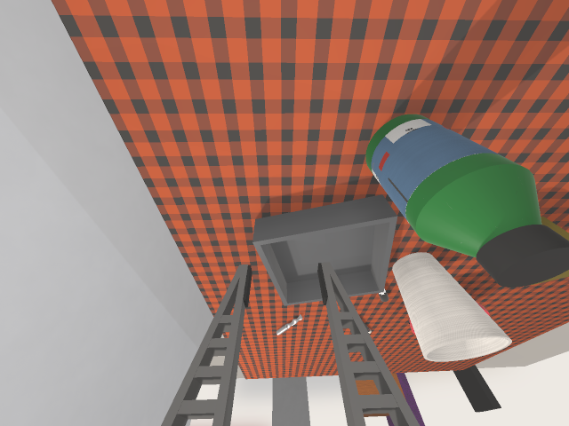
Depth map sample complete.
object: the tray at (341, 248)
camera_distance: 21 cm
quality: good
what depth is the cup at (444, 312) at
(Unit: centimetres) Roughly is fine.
17 cm

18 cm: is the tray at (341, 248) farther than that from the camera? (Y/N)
Y

